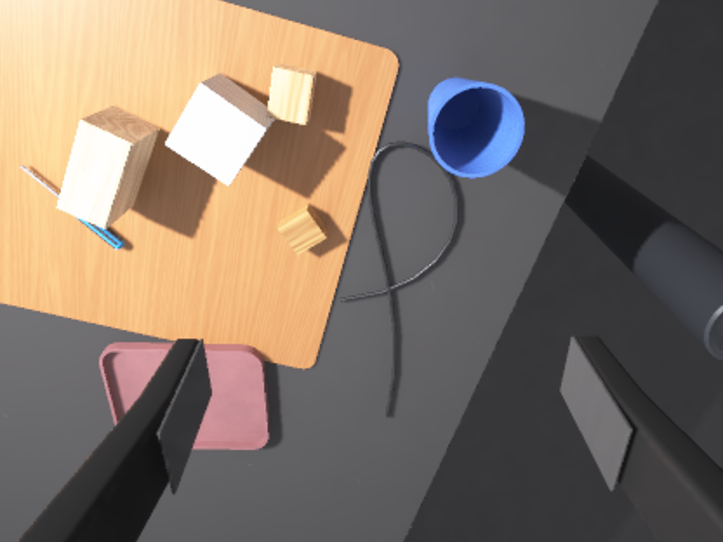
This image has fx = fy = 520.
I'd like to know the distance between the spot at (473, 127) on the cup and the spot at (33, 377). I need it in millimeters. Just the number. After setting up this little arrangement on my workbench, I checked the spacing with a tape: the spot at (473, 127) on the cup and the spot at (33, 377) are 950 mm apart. 950
